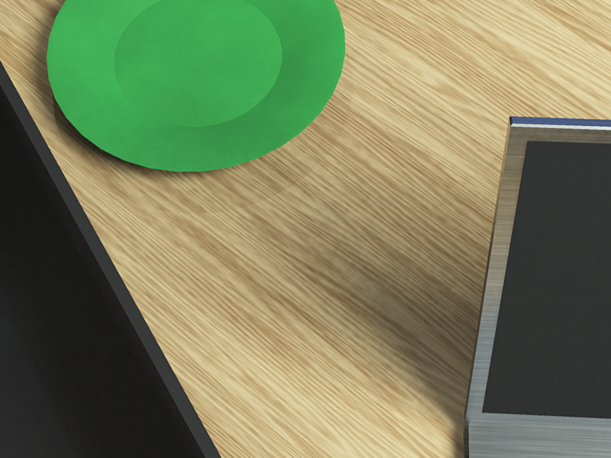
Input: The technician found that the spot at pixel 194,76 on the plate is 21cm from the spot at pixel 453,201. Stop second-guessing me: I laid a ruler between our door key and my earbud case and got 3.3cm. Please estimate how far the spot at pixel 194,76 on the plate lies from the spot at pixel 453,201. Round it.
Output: 21cm
